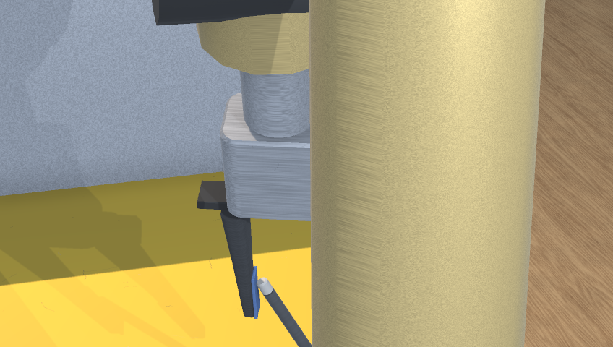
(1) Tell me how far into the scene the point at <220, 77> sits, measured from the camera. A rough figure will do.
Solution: 56 inches
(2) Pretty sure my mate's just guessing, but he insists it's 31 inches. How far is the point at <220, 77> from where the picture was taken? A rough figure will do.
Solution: 56 inches
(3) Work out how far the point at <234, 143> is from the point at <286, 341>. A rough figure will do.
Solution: 17 inches
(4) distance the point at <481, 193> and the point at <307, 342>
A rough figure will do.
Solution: 17 inches
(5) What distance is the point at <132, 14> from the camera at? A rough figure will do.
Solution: 54 inches
